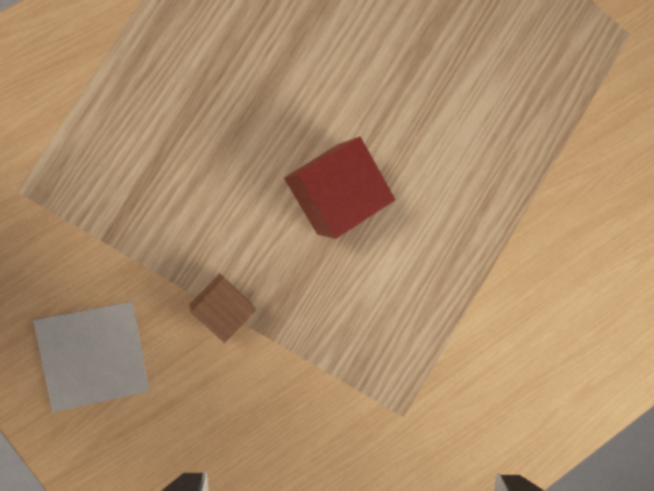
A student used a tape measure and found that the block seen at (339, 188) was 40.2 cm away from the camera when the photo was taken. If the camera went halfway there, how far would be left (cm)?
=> 20.1 centimeters
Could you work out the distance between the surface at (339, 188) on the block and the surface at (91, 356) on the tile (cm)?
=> 22.4 centimeters
